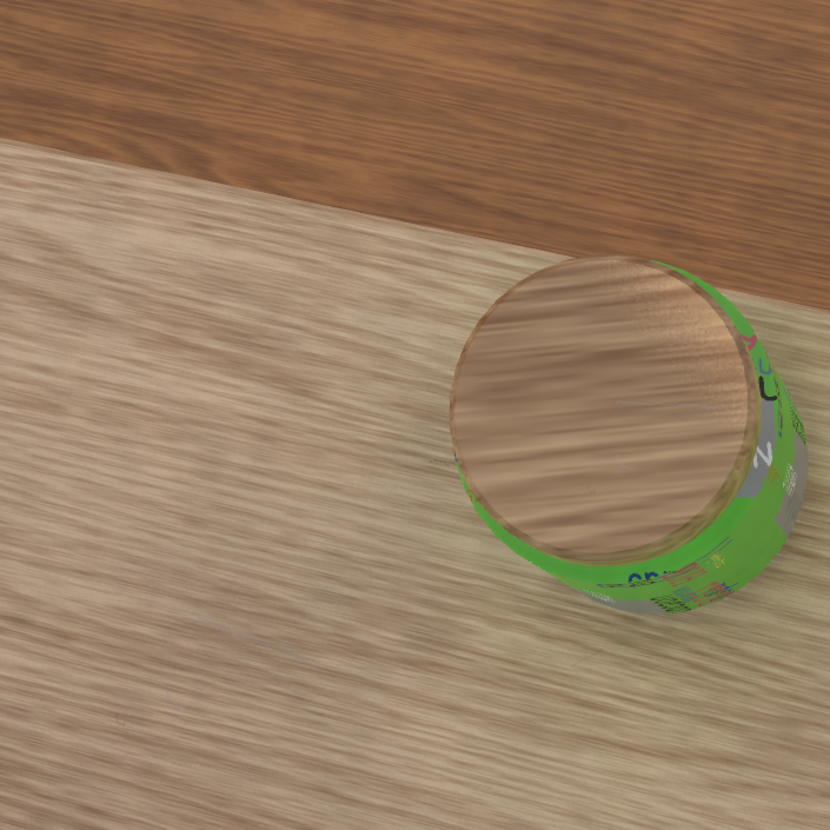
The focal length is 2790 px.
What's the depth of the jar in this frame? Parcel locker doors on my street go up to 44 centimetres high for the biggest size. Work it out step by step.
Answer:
Physical size ~ 8.6 cm
Endpoints: (484, 519), (767, 354)
Apparent size = sqrt((767 - 484)**2 + (519 - 354)**2) = 328 px
Depth = focal length * physical size / apparent size = 2790 * 8.6 / 328 = 73.2 cm
